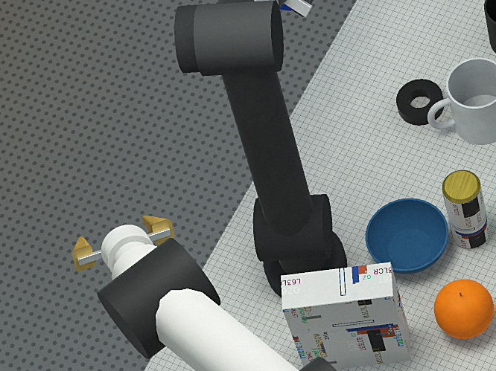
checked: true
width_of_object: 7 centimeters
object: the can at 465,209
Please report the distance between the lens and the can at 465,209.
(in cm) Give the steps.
Actual size ≈ 7.0 cm (your figure)
Edges: (447, 213), (484, 205)
Size in pixels = √((484 - 447)² + (213 - 205)²) = 38 px
Focal length ≈ 2370 px
Distance = focal length · actual size / size in pixels = 2370 · 7.0 / 38 = 436.6 cm
